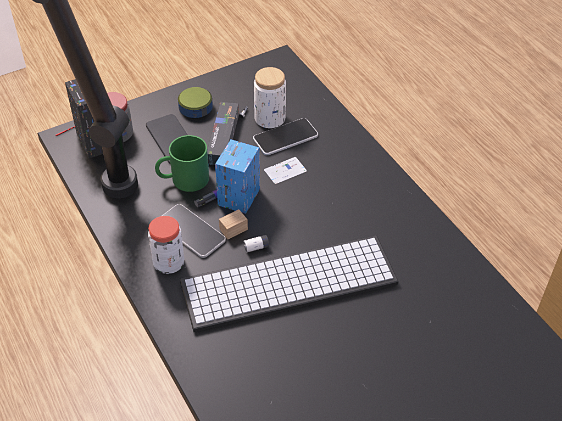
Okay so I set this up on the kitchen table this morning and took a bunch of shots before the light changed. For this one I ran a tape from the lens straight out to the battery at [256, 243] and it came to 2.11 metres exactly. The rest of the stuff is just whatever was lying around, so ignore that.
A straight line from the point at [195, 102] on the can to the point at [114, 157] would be 0.37 metres long.
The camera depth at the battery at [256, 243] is 2.11 metres.
